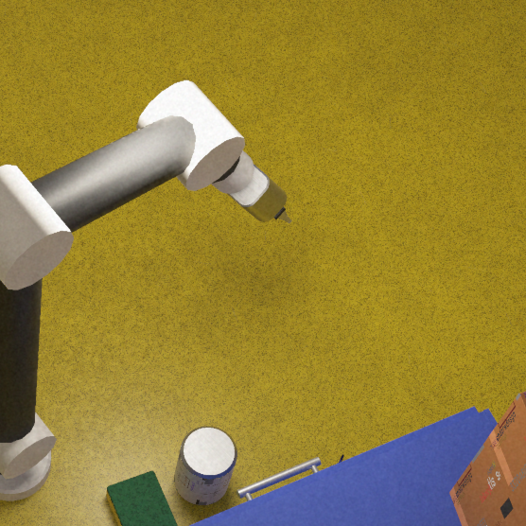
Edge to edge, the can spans 0.07 m.
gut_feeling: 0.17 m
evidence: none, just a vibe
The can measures 0.07 m across.
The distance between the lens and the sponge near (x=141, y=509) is 2.14 m.
